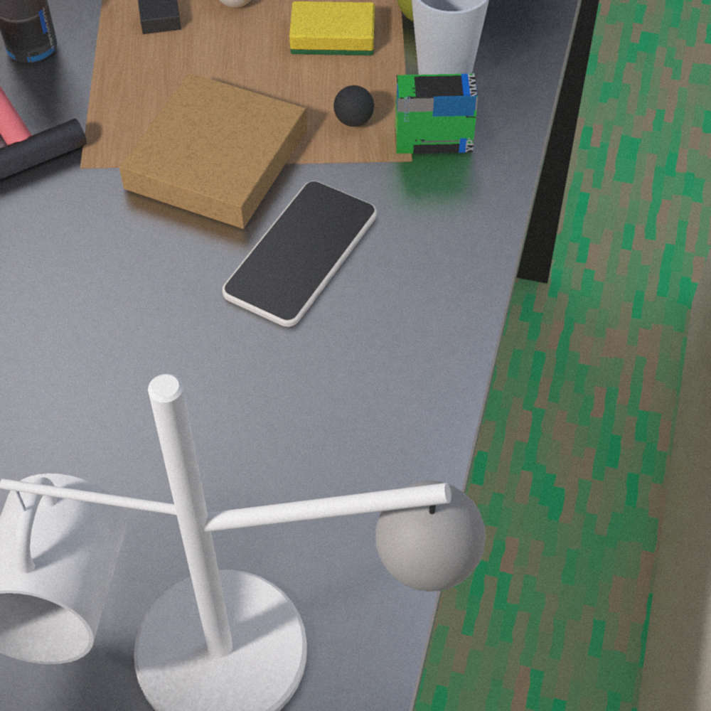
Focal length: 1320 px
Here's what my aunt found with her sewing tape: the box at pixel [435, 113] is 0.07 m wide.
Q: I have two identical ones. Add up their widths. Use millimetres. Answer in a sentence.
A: That comes to 140 millimeters.
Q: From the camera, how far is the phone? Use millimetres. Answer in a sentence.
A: That's 1116 millimeters.
